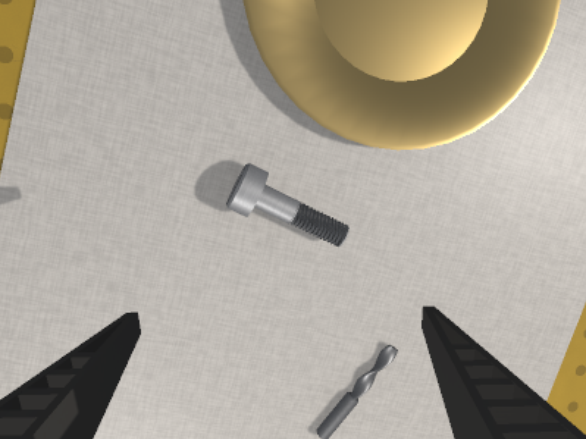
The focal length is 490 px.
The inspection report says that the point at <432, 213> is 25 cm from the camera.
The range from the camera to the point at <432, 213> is 25 cm.
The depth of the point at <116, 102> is 22.1 cm.
